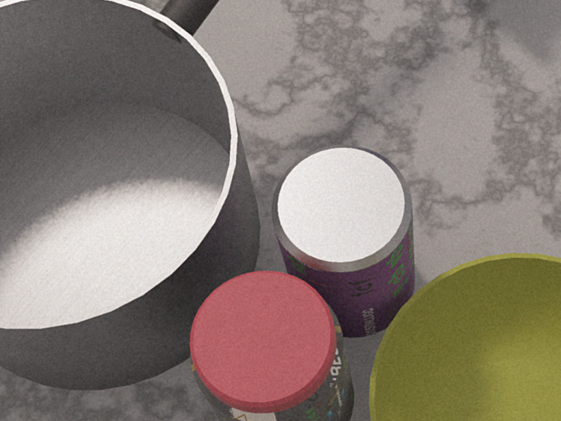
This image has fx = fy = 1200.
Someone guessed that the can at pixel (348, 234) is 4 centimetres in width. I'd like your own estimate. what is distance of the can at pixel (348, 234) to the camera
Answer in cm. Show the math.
Physical size ≈ 7.1 cm
Edges: (279, 244), (413, 239)
Apparent size = √((413 − 279)² + (244 − 239)²) = 134 px
Distance = focal length × physical size ÷ apparent size = 1200 × 7.1 ÷ 134 = 63.6 cm
